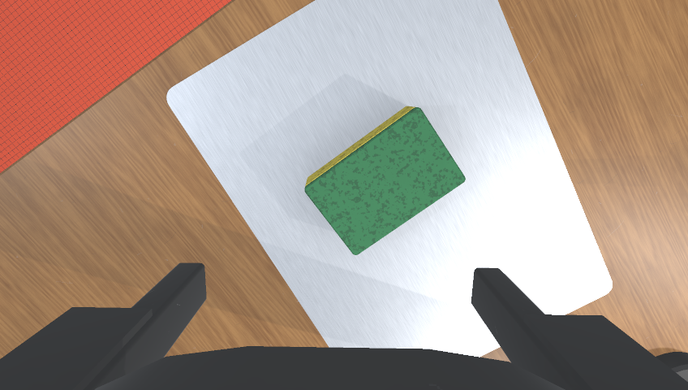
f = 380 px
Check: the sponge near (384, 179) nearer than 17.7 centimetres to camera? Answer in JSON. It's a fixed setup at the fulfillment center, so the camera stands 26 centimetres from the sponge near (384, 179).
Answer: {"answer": false}
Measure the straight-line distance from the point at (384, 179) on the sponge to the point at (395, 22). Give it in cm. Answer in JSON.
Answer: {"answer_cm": 11.1}
